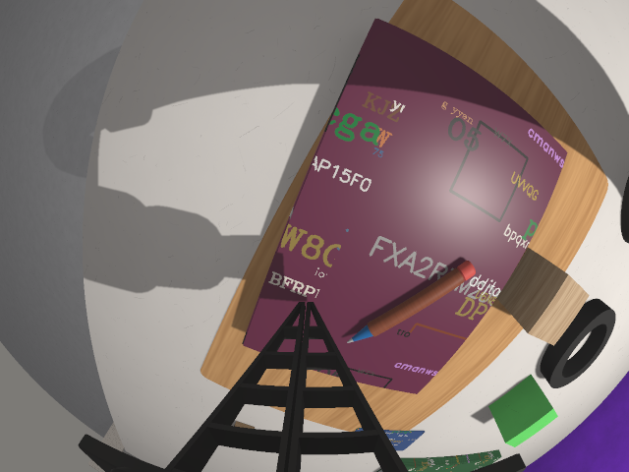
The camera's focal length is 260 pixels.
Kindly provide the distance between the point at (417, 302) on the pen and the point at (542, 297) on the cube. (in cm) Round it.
around 9 cm
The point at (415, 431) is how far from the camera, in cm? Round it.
around 22 cm
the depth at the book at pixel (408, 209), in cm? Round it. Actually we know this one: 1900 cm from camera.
1900 cm can't be right. It looks like about 13 cm.
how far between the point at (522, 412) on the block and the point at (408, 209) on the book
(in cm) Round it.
around 27 cm
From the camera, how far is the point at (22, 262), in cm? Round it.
around 114 cm
